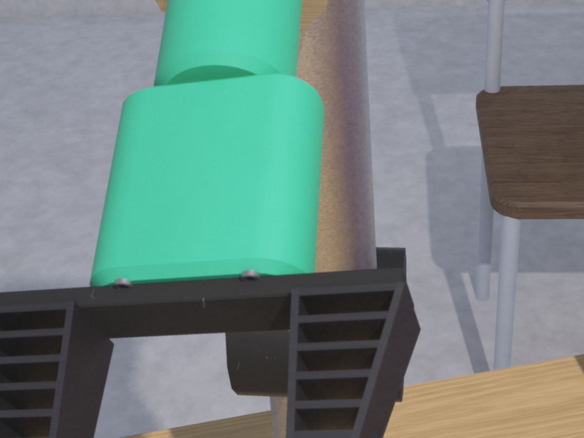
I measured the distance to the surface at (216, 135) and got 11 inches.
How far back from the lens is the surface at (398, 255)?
The depth is 20.3 inches.
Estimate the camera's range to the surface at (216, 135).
I'll go with the given 11 inches.
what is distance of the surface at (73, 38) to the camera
137.3 inches from the camera.
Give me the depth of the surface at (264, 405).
73.3 inches.
